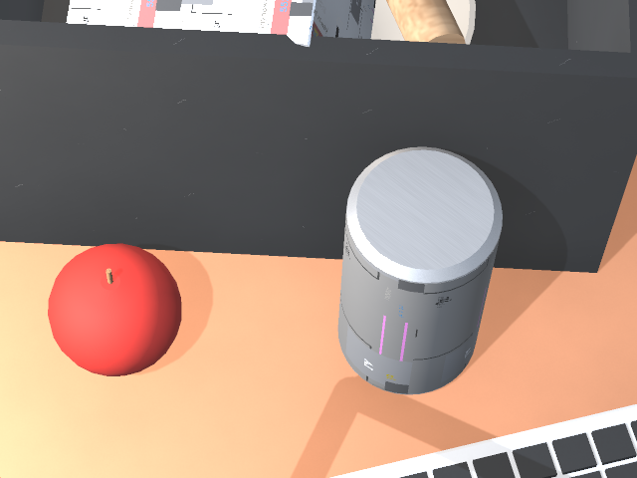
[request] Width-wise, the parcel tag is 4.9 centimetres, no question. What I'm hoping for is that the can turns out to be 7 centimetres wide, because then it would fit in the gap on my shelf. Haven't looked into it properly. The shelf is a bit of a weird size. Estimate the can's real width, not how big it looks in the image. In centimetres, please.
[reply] 6.4
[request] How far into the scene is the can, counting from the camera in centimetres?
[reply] 75.9
